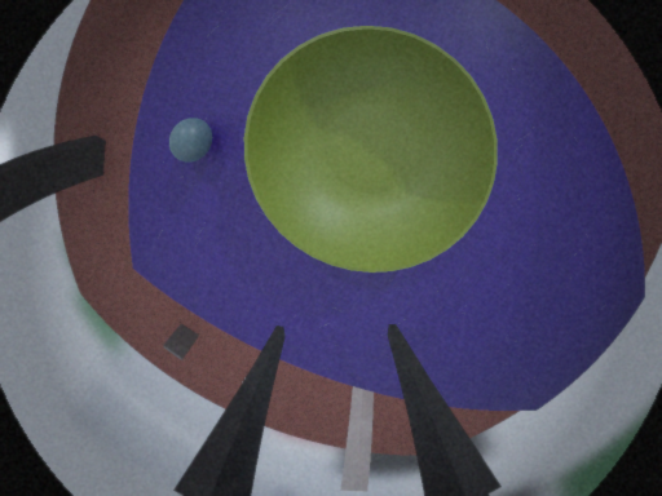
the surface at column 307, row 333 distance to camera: 0.282 m.
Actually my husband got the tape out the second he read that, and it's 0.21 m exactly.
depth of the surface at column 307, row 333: 0.21 m.
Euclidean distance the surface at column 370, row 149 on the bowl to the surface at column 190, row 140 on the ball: 0.116 m.
